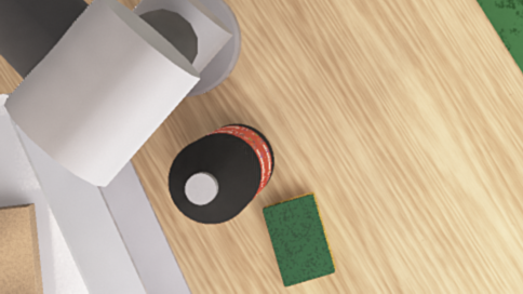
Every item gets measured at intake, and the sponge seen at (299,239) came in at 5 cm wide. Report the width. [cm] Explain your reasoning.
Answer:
Real size = 5.0 cm (as stated)
Answer: 5.0 cm
